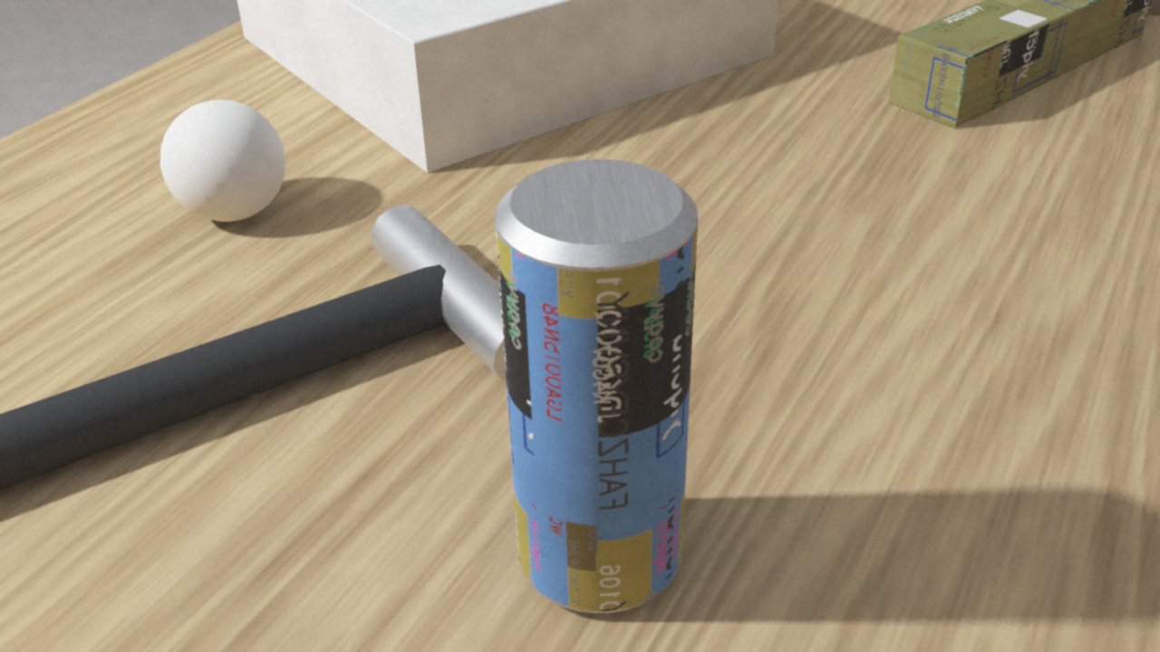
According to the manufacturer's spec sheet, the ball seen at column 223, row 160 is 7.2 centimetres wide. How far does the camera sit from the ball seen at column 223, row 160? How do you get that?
Physical size = 7.2 cm (given)
Opposite edges: (172, 124), (273, 197)
Size in the image = √((273 − 172)² + (197 − 124)²) = 125 px
Focal length ≈ 1170 px
Distance from the camera = focal length × physical size ÷ size in the image = 1170 × 7.2 ÷ 125 = 67.4 cm
